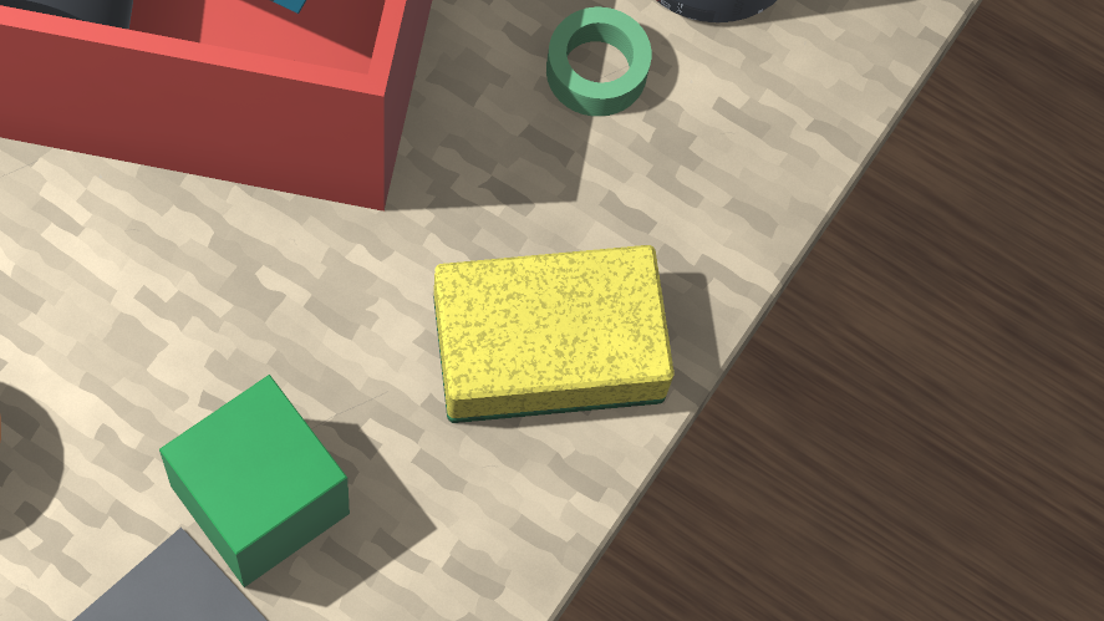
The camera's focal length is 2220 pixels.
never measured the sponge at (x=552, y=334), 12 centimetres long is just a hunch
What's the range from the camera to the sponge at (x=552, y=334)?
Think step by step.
Actual span ~ 10.2 cm
Edges: (439, 344), (667, 322)
Apparent span = sqrt((667 - 439)**2 + (344 - 322)**2) = 229 px
Distance = focal length * actual span / apparent span = 2220 * 10.2 / 229 = 98.9 cm
